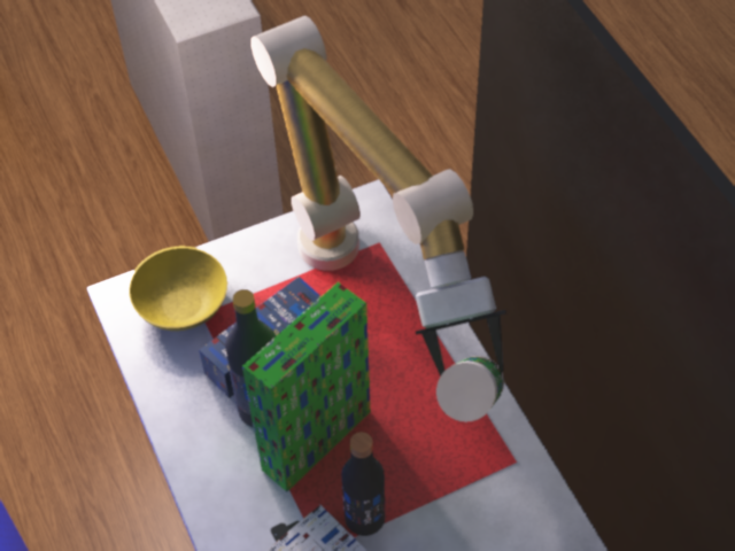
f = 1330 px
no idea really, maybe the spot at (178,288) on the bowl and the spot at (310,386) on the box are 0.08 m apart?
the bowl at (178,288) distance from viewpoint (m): 2.2
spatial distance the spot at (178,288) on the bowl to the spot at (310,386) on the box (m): 0.46
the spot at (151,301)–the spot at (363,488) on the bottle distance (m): 0.56
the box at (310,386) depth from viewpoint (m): 1.83
